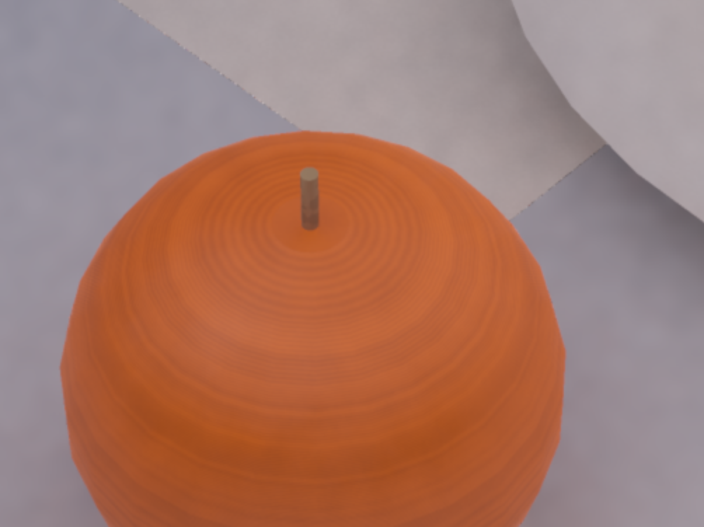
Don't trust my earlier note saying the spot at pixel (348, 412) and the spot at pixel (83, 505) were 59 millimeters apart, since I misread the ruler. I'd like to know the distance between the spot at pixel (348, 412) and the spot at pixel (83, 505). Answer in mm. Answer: Estimated: 78 millimeters.
